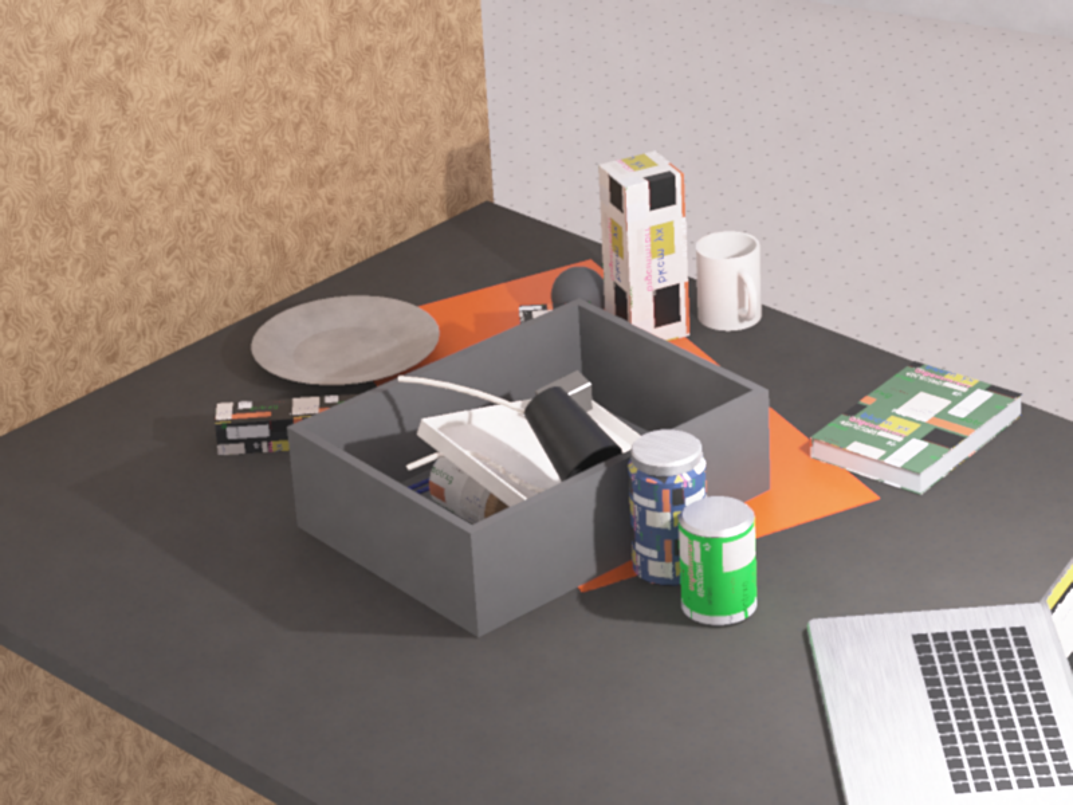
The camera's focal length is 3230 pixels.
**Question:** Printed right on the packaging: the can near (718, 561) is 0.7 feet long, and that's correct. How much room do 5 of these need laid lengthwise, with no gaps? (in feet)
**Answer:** Going by the figure you gave, it's 3.5 feet.

